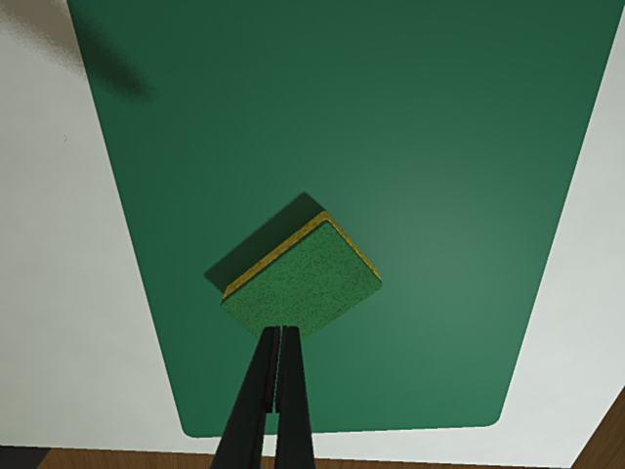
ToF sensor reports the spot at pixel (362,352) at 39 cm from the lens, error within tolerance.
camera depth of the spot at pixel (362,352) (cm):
39
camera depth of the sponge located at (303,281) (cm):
30.9
